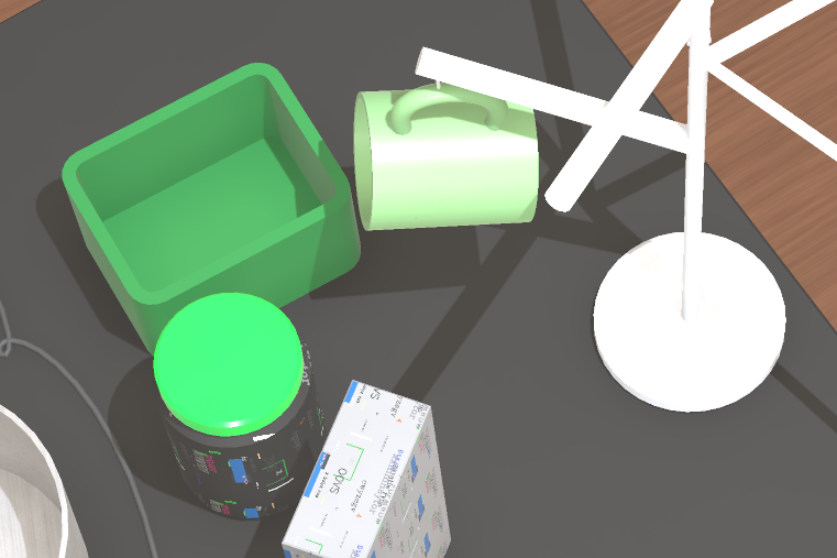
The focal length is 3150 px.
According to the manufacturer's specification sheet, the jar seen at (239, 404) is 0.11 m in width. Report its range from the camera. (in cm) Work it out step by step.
True size ~ 11.0 cm (as stated)
Edges: (167, 429), (315, 380)
Apparent size = sqrt((315 - 167)**2 + (429 - 380)**2) = 156 px
Distance = focal length * true size / apparent size = 3150 * 11.0 / 156 = 222.1 cm
